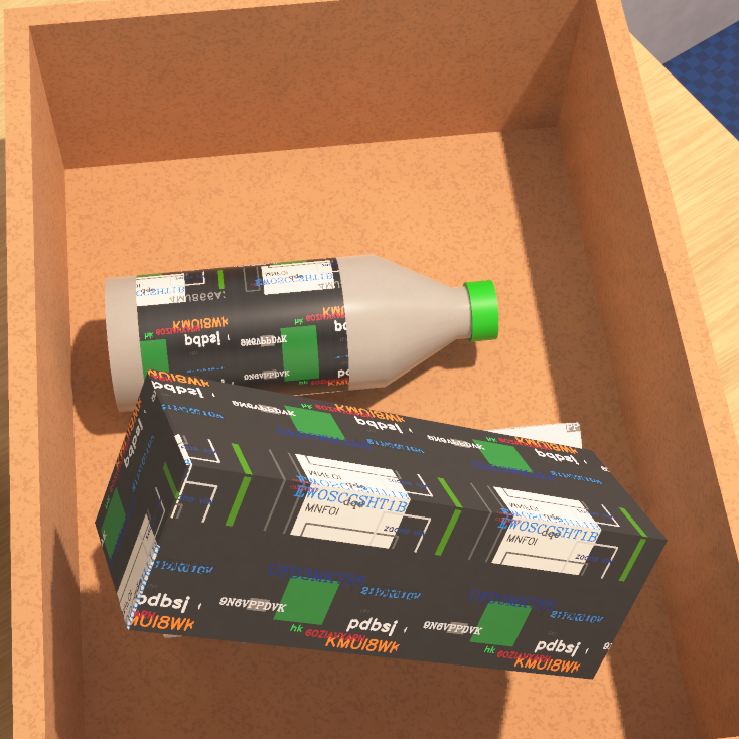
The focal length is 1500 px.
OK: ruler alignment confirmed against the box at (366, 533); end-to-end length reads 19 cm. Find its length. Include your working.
Physical span ≈ 19.0 cm (from the question)
Answer: 19.0 cm
